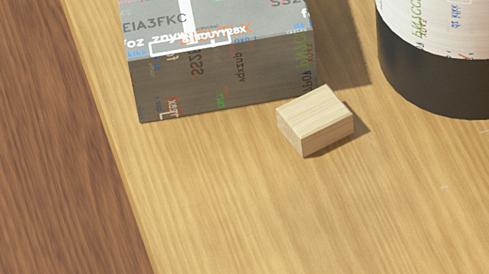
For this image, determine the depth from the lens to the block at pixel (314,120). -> approx. 83cm
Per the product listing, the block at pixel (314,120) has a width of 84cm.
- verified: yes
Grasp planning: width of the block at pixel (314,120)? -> That 84cm doesn't fit this picture. I'd estimate 3cm.
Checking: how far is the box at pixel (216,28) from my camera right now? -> approx. 83cm
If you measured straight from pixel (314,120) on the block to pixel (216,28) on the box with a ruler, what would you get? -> approx. 6cm
